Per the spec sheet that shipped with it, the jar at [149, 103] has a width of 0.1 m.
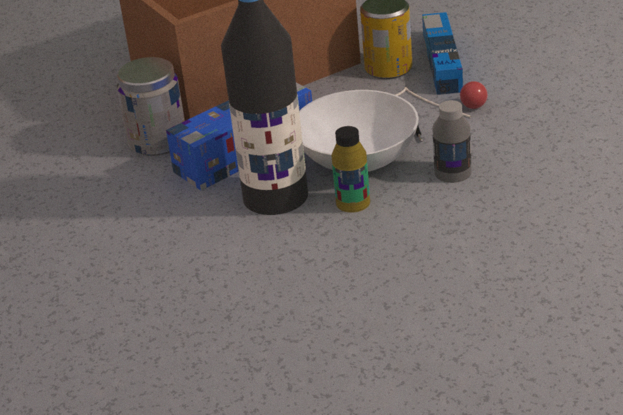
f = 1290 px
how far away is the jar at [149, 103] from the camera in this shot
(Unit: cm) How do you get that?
Physical size = 10.0 cm, as given
Opposite edges: (122, 112), (181, 100)
Size in the image = √((181 - 122)² + (112 - 100)²) = 60 px
Depth = focal length · physical size / size in the image = 1290 · 10.0 / 60 = 215.0 cm
